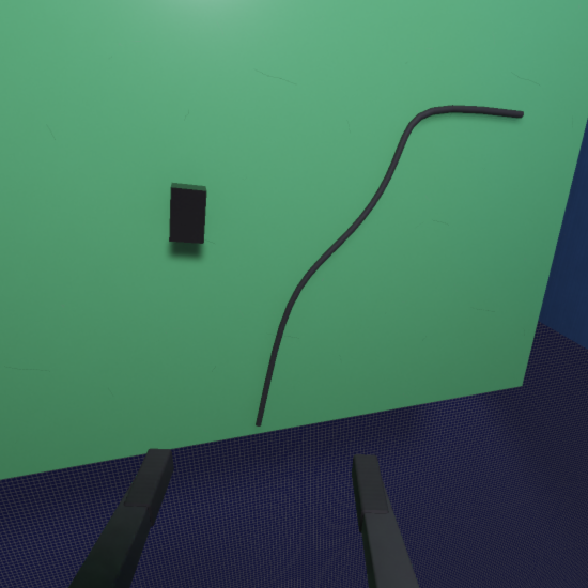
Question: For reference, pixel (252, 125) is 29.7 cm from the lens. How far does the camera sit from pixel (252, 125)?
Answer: 29.7 cm

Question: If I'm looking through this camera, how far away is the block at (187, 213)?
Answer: about 28.7 cm

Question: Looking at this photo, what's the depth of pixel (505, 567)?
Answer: about 201.8 cm

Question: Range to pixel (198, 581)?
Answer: about 153.7 cm

